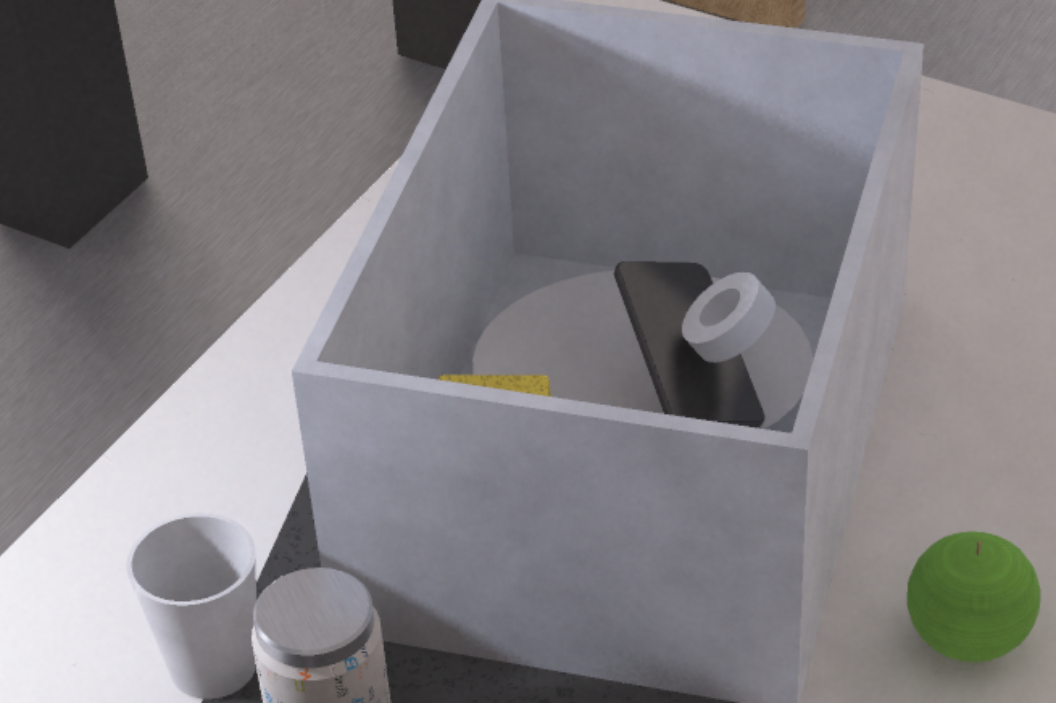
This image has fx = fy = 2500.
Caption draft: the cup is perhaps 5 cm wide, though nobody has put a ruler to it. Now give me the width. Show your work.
Distance from the camera: about 148.7 cm
Endpoints: (141, 605), (253, 605)
Span in pixels = 253 - 141 = 112 px
Real span = distance from the camera * span in pixels / focal length = 148.7 * 112 / 2500 = 6.7 cm
